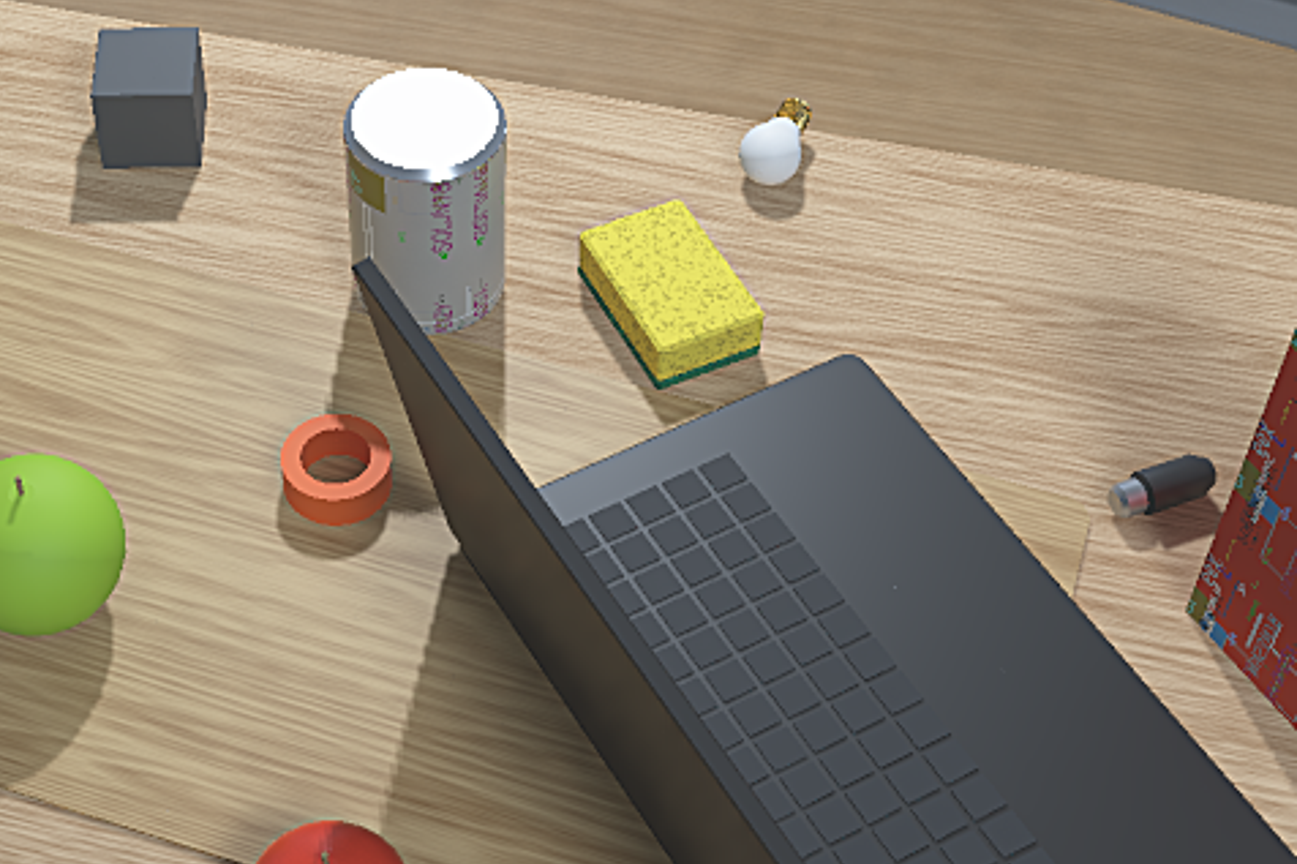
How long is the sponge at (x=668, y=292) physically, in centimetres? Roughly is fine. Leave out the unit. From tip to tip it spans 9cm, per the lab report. 9
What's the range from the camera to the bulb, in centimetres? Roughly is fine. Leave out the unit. 120
